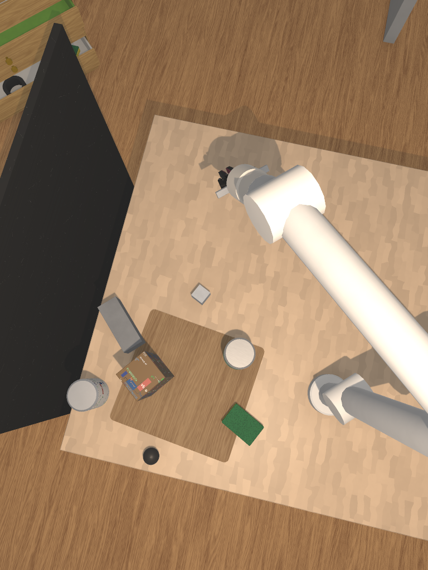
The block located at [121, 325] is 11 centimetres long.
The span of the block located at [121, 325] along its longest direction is 11 centimetres.
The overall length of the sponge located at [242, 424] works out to 7.2 centimetres.
